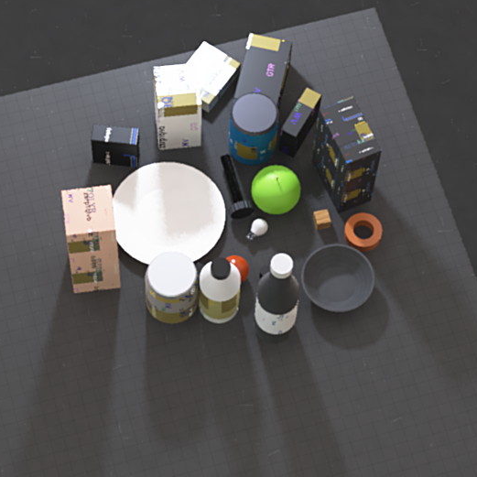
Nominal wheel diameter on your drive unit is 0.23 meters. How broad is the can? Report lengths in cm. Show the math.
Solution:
Depth ~ 275.7 cm
Edges: (229, 127), (276, 130)
Size in pixels = sqrt((276 - 229)**2 + (130 - 127)**2) = 47 px
Focal length ~ 1830 px
True size = depth * size in pixels / focal length = 275.7 * 47 / 1830 = 7.1 cm
